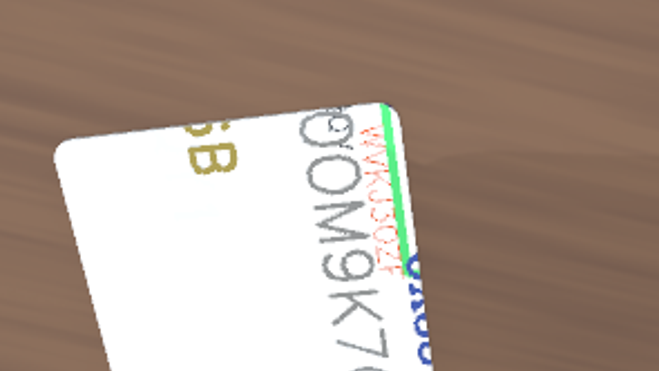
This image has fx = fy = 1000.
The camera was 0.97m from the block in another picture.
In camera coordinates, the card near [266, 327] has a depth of 0.17m.
